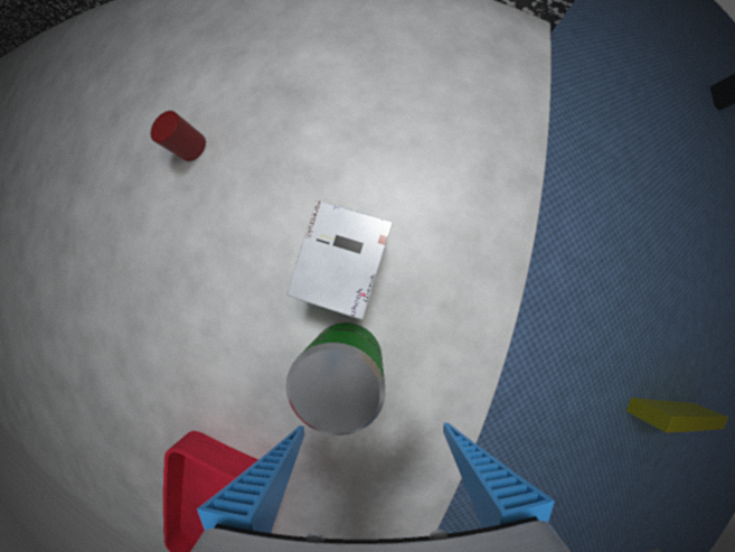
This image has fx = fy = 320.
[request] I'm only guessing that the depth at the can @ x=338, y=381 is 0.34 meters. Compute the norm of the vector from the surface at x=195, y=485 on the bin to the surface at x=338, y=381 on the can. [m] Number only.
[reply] 0.327
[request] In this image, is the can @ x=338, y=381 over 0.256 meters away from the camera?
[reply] nope
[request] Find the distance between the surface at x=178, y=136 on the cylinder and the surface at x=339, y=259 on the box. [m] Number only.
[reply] 0.231
